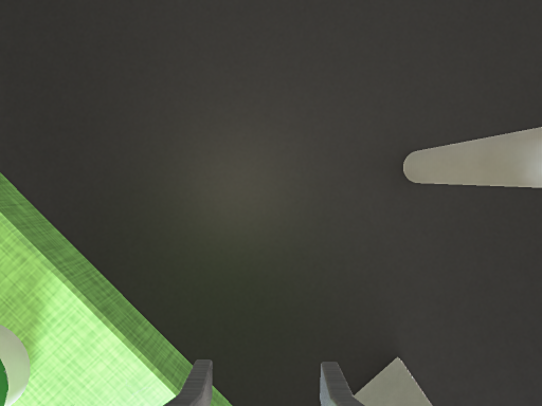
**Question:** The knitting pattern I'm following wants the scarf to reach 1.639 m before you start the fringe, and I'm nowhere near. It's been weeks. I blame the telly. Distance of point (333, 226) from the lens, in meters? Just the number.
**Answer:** 0.989

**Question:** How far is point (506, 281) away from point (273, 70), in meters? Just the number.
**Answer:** 0.884

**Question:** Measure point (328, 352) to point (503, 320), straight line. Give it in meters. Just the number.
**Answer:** 0.506

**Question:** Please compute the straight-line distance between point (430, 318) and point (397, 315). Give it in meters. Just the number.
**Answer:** 0.094

